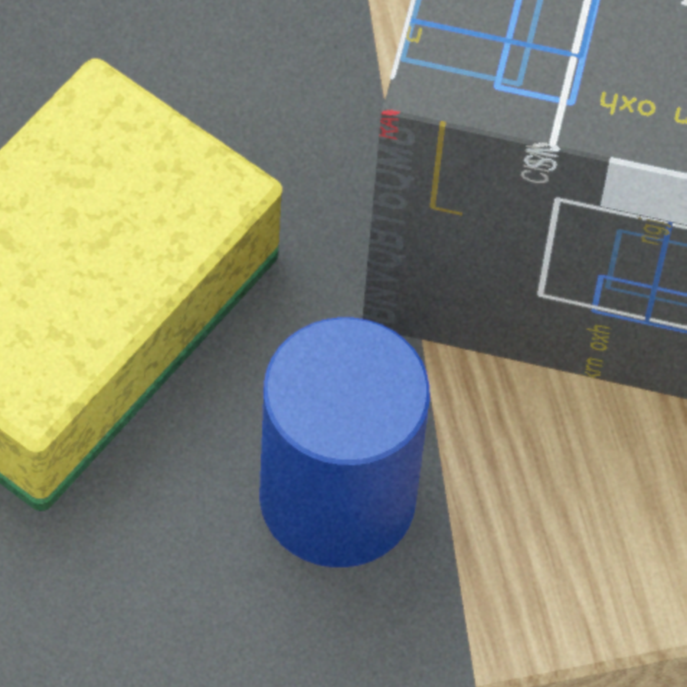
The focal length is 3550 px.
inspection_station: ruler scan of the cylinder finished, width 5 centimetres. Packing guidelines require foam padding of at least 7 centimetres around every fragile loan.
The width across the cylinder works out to 5 centimetres.
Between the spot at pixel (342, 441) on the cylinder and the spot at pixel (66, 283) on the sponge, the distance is 12 centimetres.
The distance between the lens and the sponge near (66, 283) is 116 centimetres.
